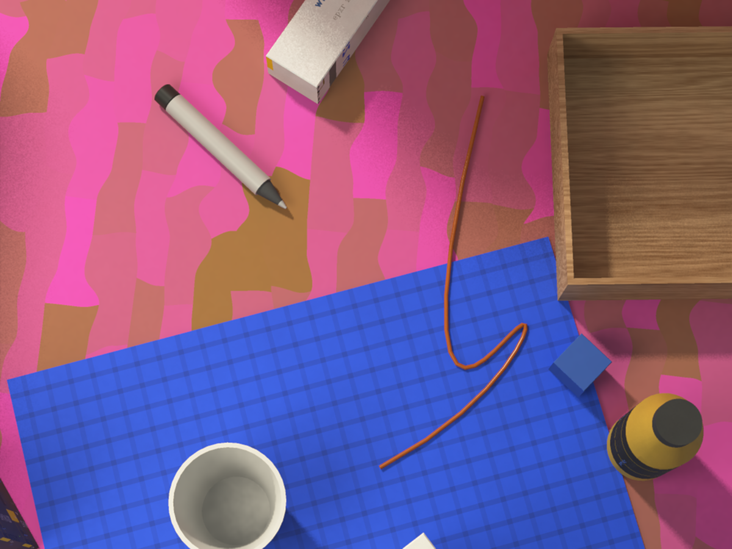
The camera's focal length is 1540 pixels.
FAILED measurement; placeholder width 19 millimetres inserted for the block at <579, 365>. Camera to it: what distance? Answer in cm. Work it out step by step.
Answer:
Real span ≈ 3.5 cm
Edge pixels: (563, 382), (596, 347)
Span in pixels = √((596 − 563)² + (382 − 347)²) = 48 px
Distance from the camera = focal length × real span / span in pixels = 1540 × 3.5 / 48 = 112.3 cm
